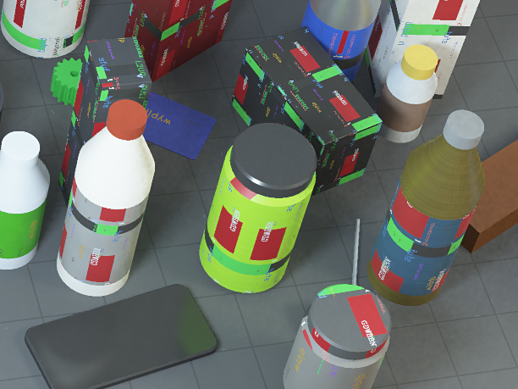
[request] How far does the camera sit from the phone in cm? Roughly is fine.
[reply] 188 centimetres
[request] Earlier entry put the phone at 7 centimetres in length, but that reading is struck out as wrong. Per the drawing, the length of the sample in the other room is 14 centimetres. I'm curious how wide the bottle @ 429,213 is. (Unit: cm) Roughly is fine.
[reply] 6 centimetres
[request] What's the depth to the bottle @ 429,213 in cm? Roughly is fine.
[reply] 187 centimetres
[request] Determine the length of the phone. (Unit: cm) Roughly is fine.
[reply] 15 centimetres
